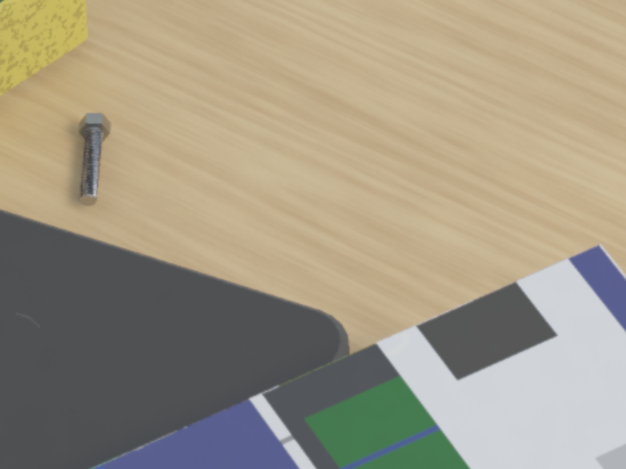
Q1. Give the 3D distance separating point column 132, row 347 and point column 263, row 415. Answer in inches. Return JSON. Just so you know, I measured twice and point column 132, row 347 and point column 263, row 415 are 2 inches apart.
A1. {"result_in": 2}

